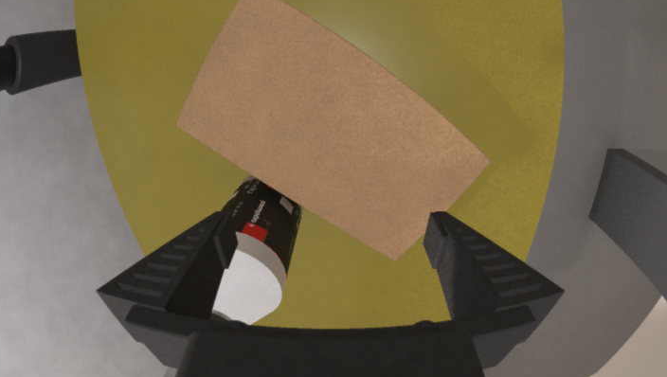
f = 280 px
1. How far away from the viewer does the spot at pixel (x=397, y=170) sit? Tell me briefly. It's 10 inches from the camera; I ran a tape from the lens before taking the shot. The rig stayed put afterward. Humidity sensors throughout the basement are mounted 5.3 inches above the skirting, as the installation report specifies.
According to the information above, 10 inches.
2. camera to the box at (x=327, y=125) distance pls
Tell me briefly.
9.3 inches.
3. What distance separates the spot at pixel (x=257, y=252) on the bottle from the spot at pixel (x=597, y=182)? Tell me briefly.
82.7 inches
